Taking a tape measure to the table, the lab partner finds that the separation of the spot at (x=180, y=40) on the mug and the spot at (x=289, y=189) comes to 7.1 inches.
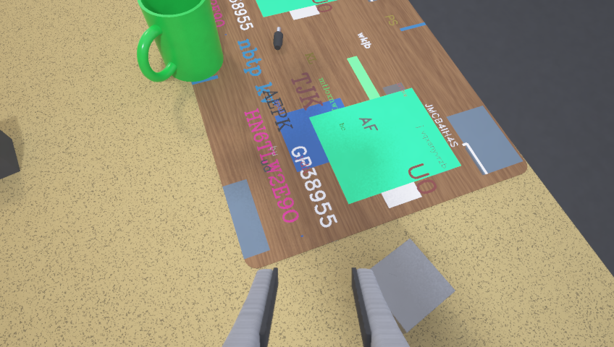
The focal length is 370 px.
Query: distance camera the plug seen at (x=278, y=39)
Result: 17.1 inches
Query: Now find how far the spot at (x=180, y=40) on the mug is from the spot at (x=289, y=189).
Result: 7.1 inches
